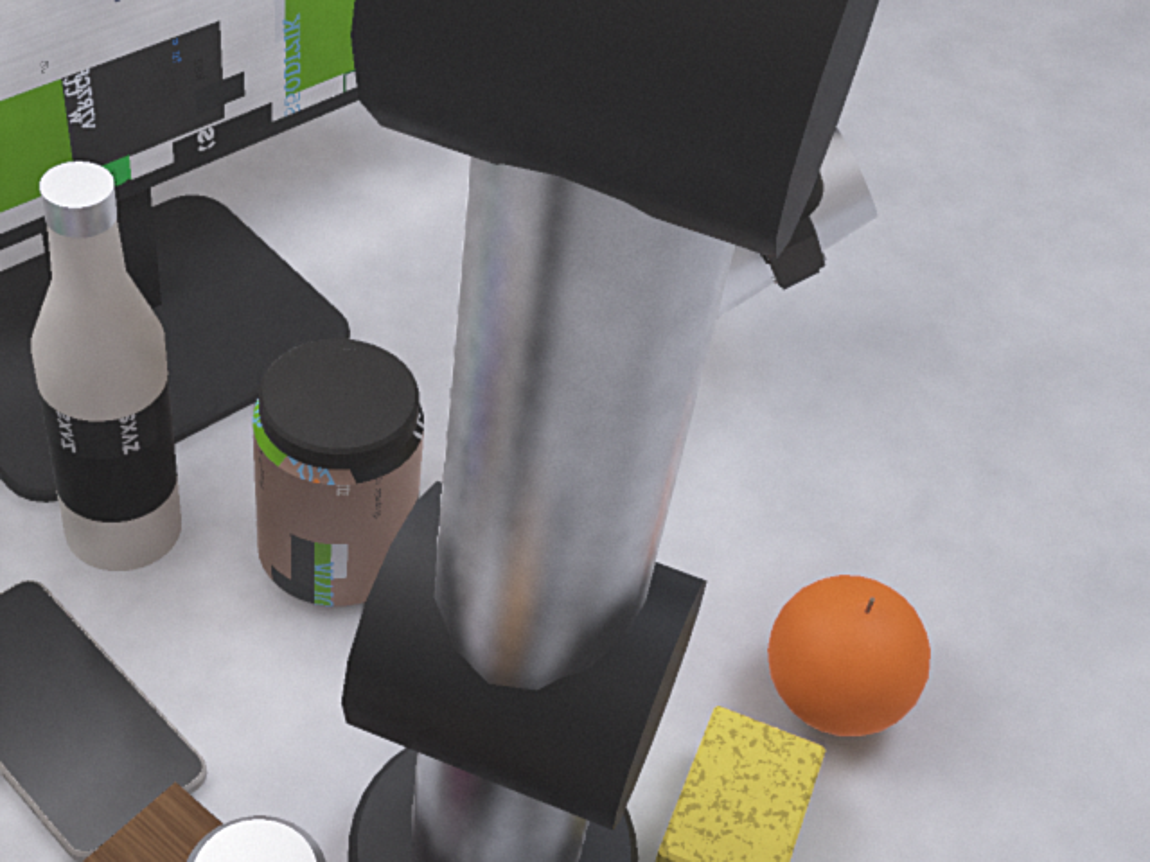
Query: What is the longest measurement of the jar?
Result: 13.8 cm
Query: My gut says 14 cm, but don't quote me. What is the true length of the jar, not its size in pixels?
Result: 13.8 cm
